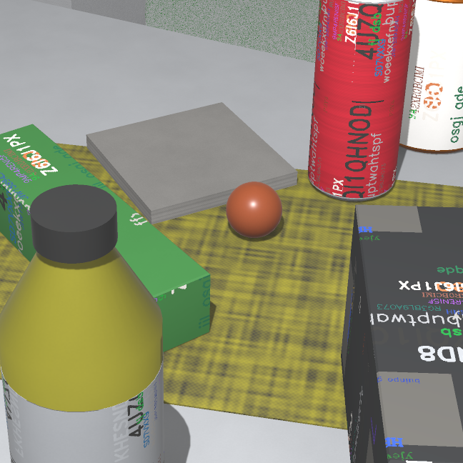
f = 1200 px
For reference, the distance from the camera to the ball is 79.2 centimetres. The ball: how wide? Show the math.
Distance from the camera = 79.2 cm (given)
Edges: (226, 209), (281, 209)
Size in the image = 281 - 226 = 55 px
Physical size = distance from the camera × size in the image / focal length = 79.2 × 55 / 1200 = 3.6 cm
